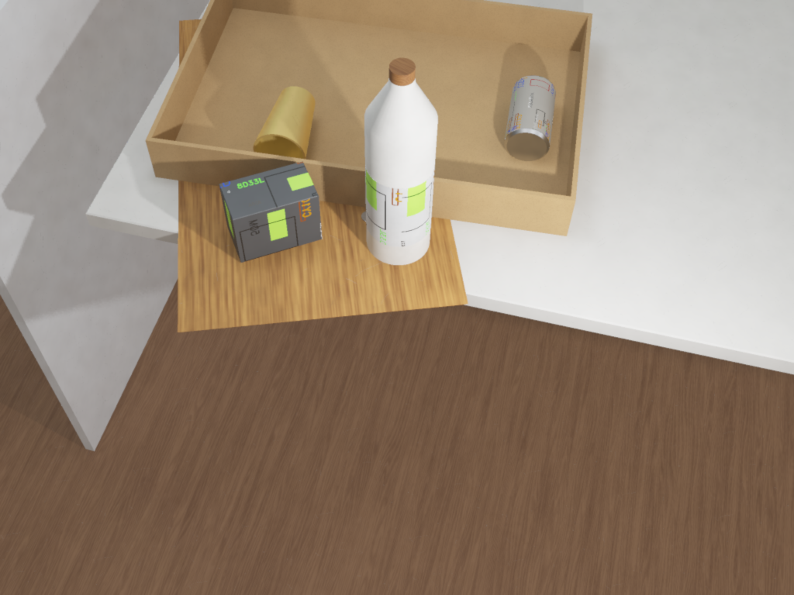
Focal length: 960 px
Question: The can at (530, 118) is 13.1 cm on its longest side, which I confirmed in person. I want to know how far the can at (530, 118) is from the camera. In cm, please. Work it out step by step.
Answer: True size ≈ 13.1 cm (given)
Edge pixels: (524, 160), (536, 76)
Size in the image = √((536 - 524)² + (160 - 76)²) = 85 px
Distance = focal length · true size / size in the image = 960 · 13.1 / 85 = 148.0 cm
